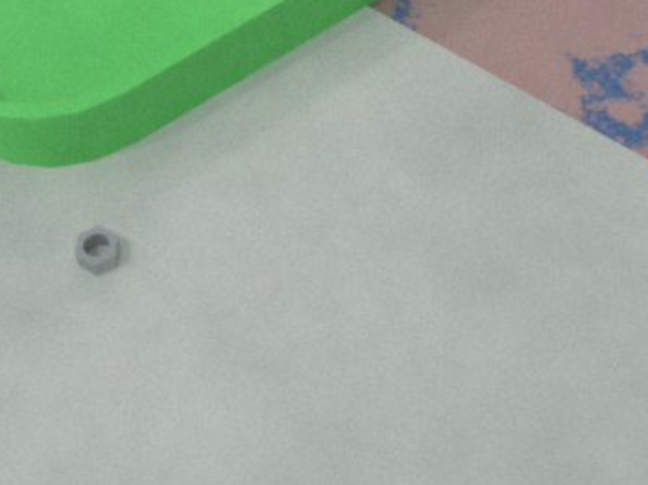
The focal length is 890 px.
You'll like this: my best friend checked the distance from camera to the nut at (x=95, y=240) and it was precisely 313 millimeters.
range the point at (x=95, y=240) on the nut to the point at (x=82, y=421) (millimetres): 68
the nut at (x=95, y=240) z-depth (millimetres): 313
